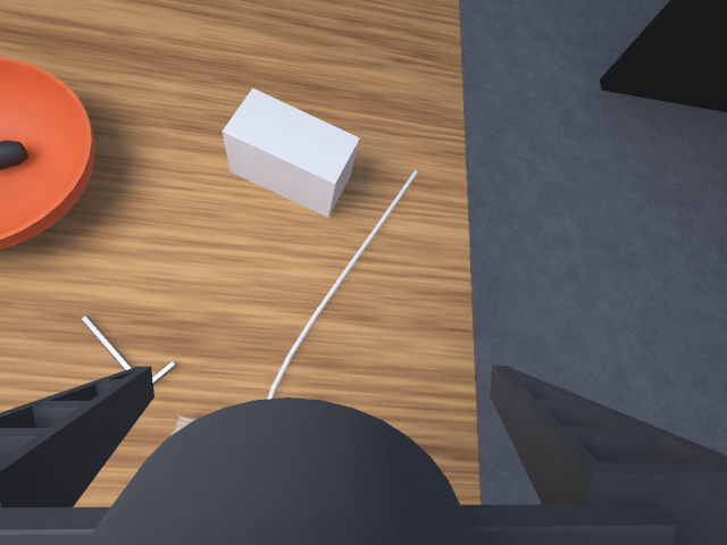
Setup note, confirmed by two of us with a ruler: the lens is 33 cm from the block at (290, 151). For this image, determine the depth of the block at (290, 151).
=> 33 cm
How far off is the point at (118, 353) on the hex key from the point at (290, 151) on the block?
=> Around 18.9 cm
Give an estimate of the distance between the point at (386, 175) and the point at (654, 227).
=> Around 138.2 cm
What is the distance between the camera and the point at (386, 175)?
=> Around 40.3 cm
